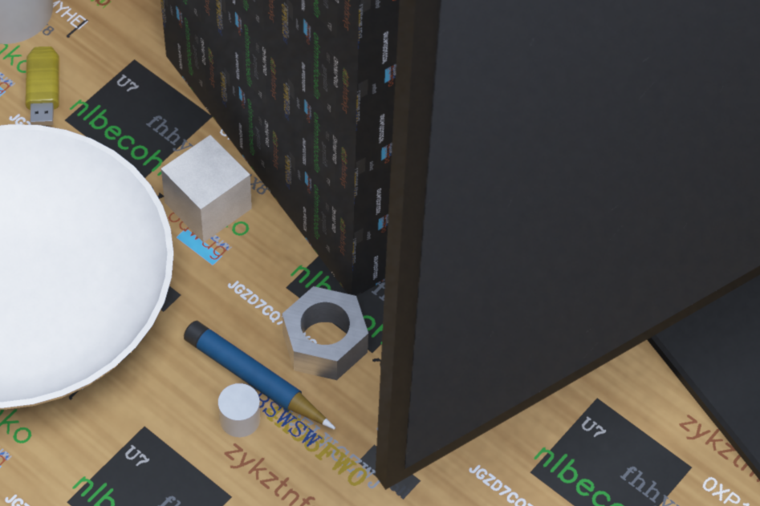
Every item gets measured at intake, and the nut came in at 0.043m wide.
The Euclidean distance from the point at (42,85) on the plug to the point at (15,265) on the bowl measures 0.117m.
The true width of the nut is 0.043m.
